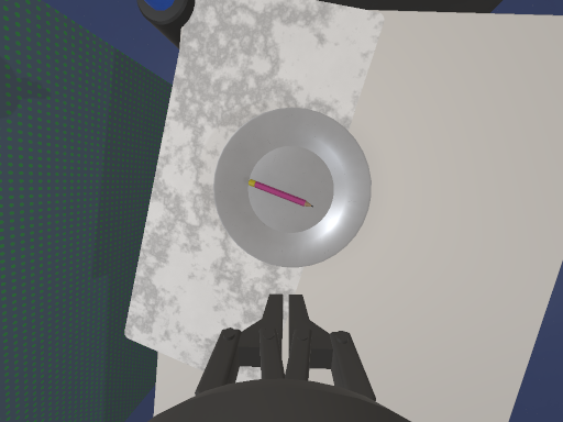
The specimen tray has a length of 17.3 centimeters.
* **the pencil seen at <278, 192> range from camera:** 36.1 centimeters
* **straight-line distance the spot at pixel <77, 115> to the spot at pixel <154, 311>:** 46.4 centimeters
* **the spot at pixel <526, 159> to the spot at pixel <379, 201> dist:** 19.2 centimeters
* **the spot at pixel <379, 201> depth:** 35 centimeters
